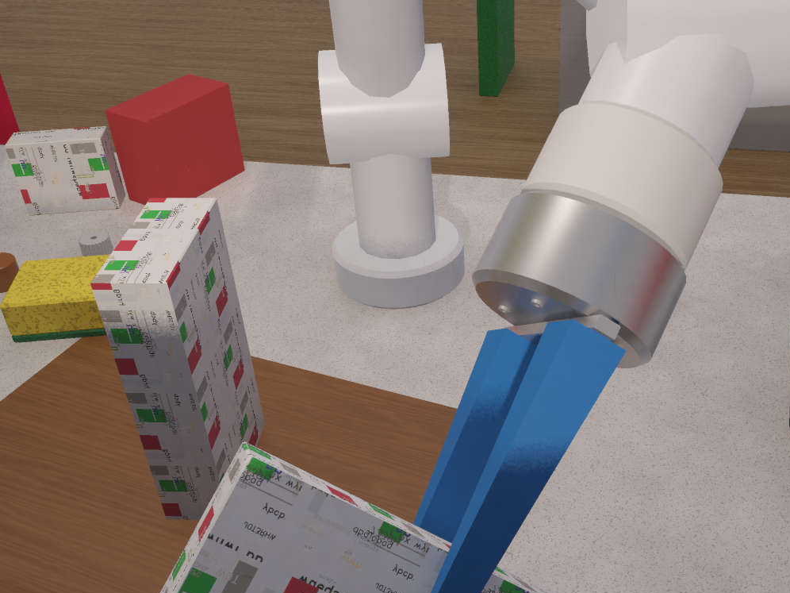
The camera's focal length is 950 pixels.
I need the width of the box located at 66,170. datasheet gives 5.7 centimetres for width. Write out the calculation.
Physical span = 5.7 cm (as stated)
So the width is 5.7 cm.
